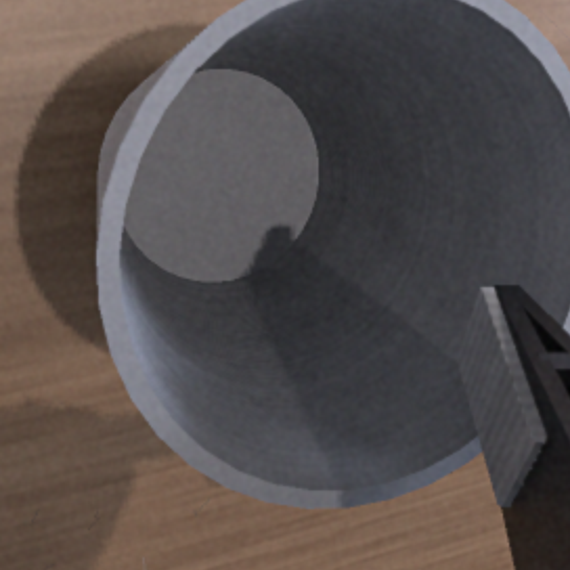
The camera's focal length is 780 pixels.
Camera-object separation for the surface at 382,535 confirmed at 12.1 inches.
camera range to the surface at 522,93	6.5 inches
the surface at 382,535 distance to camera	12.1 inches
